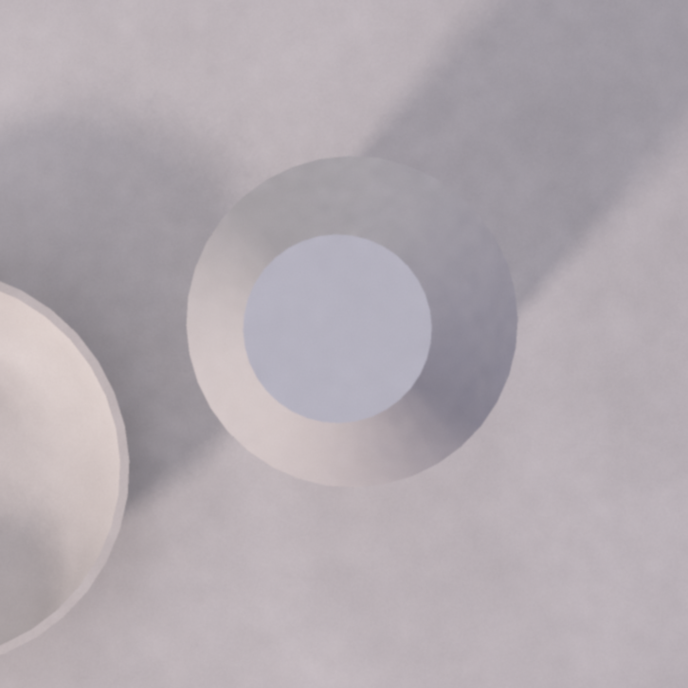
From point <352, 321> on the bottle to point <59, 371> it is 307 mm.
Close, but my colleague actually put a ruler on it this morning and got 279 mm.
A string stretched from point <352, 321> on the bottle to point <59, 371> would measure 279 mm.
